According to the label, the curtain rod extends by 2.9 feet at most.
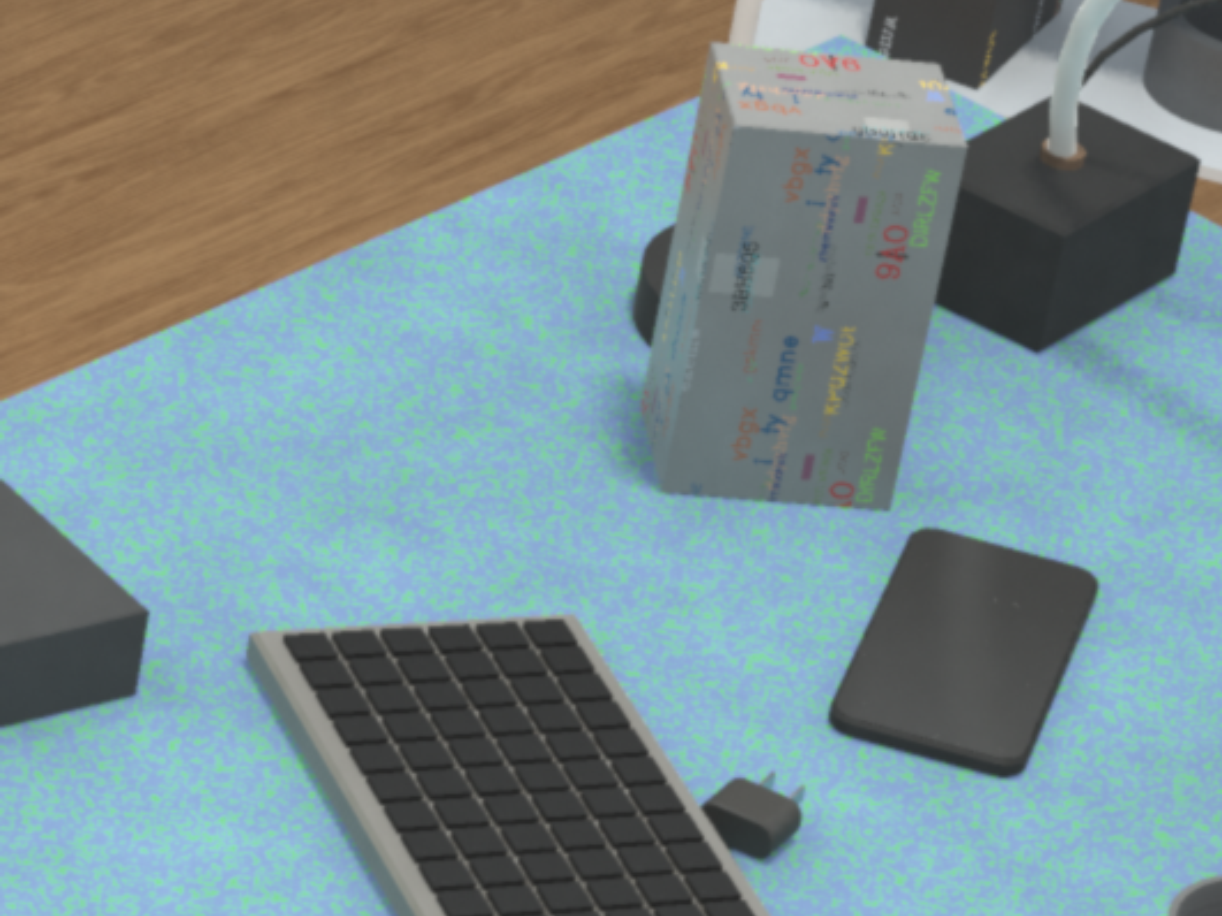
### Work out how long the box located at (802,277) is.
~0.6 feet

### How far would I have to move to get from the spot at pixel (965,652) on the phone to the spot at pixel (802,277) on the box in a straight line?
~0.5 feet

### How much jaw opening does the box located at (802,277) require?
~0.3 feet

